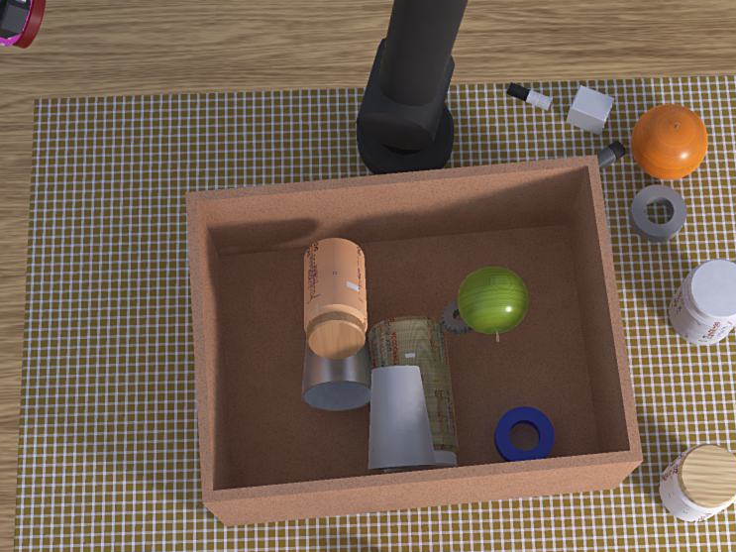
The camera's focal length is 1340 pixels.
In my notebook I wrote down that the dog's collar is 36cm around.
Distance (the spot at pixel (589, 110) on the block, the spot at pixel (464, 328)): 29cm
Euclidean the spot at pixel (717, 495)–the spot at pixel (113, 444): 61cm
